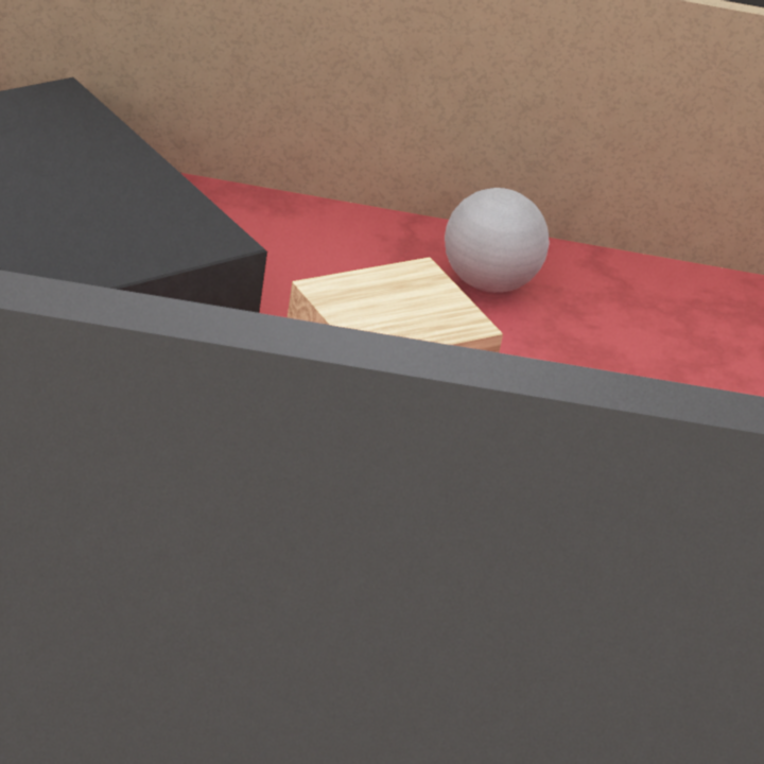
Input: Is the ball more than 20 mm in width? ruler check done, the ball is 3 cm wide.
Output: yes
